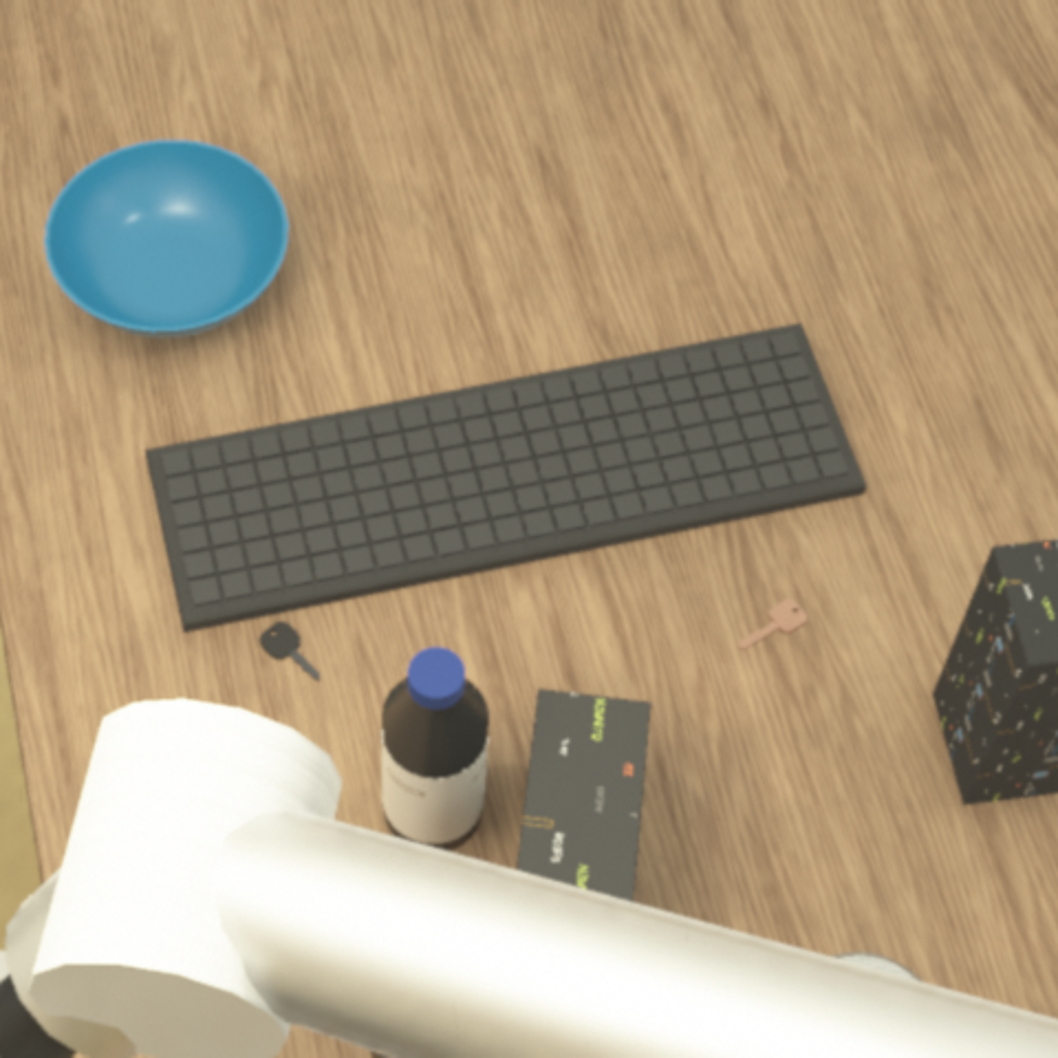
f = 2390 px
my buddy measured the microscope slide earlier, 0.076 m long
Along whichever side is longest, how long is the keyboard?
Probably 0.43 m.
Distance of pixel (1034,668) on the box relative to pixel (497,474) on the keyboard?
My estimate is 0.38 m.
